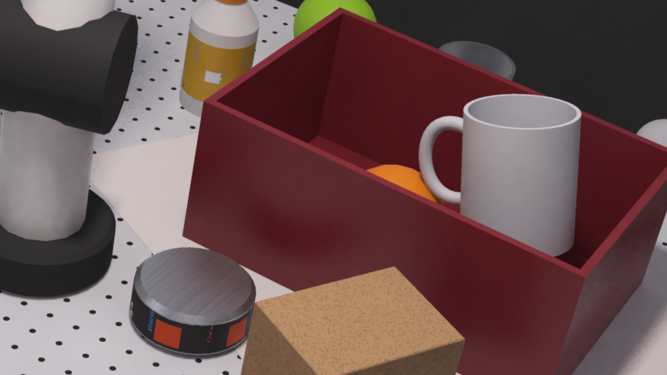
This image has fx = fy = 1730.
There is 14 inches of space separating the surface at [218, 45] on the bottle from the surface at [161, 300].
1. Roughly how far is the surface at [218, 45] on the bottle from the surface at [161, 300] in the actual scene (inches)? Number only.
14
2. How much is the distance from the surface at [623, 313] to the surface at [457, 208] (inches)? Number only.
7.6
